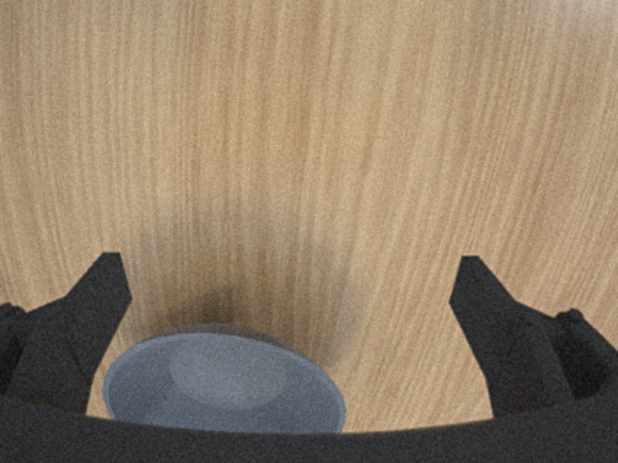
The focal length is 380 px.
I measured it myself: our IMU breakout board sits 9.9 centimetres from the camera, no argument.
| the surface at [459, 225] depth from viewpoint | 16.6 centimetres |
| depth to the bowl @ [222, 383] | 19.7 centimetres |
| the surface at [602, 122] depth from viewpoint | 14.5 centimetres |
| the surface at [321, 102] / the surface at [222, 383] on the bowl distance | 15.4 centimetres |
